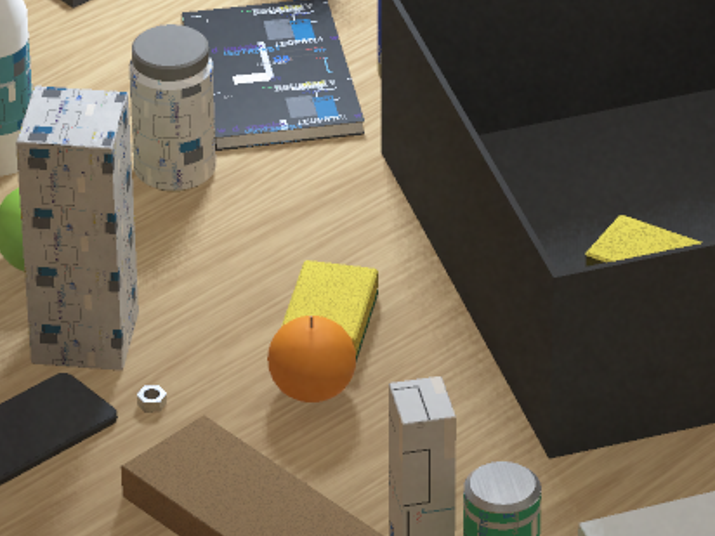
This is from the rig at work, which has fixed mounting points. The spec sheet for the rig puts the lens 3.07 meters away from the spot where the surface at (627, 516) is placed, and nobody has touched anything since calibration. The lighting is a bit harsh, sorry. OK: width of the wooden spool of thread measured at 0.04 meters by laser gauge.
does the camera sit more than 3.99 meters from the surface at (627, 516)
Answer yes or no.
No
